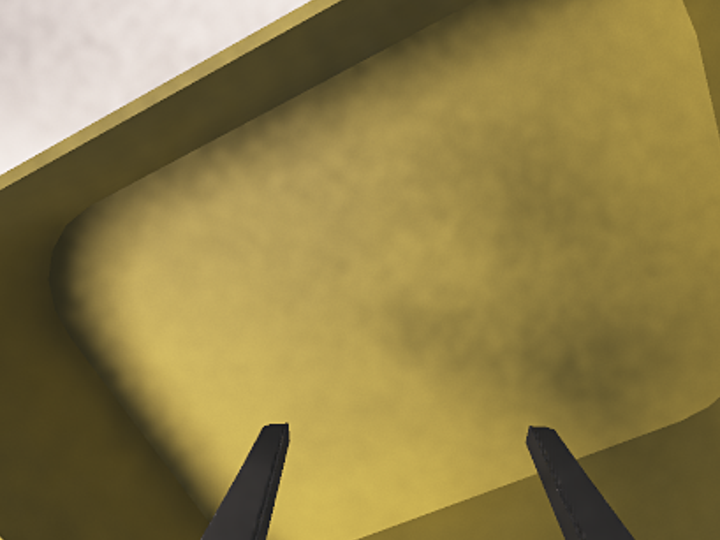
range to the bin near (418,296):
18.8 centimetres
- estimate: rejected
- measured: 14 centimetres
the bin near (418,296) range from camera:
14 centimetres
